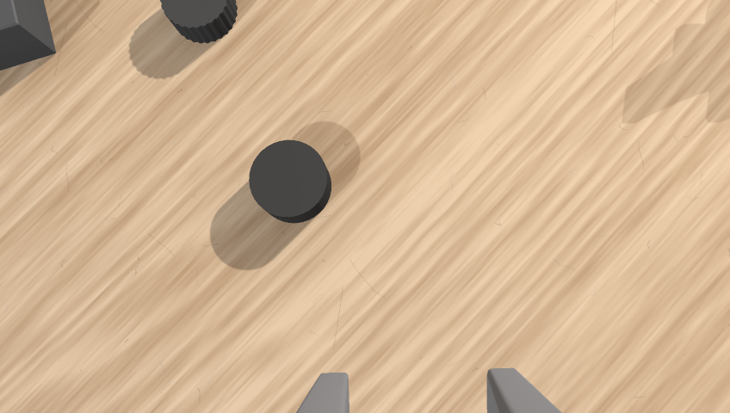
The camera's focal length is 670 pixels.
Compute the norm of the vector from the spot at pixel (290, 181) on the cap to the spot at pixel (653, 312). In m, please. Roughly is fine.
0.19

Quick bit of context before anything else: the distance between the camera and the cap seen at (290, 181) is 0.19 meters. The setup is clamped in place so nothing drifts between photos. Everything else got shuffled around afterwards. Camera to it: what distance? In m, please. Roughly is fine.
0.19

